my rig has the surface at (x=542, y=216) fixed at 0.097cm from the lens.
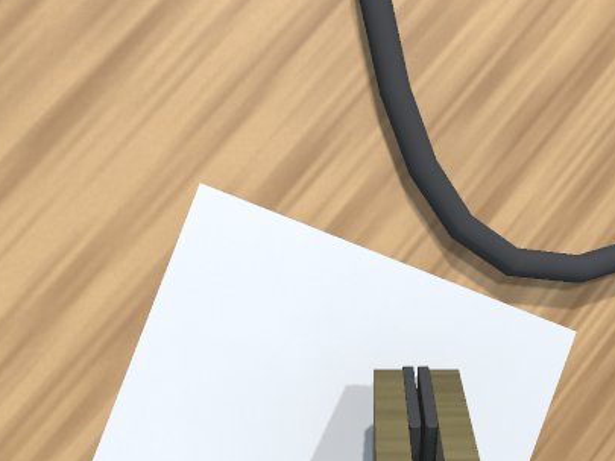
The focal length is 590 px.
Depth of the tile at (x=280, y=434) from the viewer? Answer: 11.6cm.
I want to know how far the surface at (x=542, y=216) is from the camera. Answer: 0.097cm can't be right. It looks like about 12.8cm.
